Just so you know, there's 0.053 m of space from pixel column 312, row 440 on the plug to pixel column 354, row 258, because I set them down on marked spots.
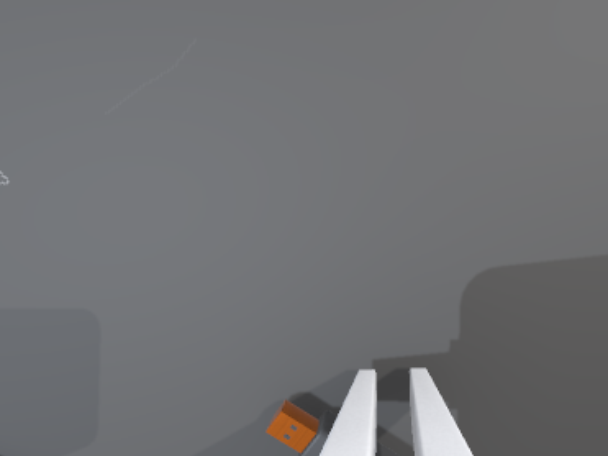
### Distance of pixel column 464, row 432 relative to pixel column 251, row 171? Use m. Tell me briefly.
Straight line: 0.1 m.

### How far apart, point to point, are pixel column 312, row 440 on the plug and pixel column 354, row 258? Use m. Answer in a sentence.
It comes to 0.053 m.

